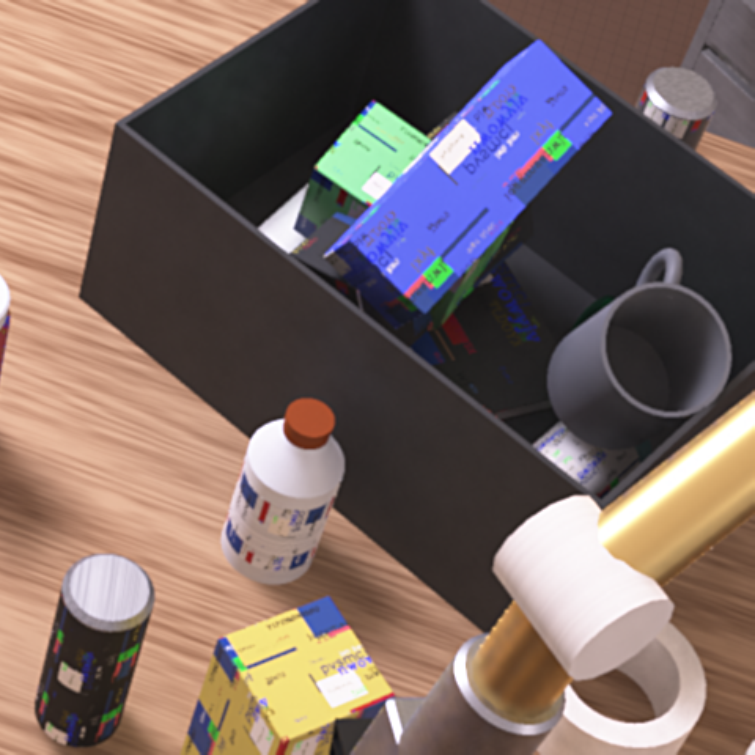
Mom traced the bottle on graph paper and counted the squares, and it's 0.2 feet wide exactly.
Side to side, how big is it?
0.2 feet
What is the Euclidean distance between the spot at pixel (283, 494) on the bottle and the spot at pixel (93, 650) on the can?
~0.6 feet
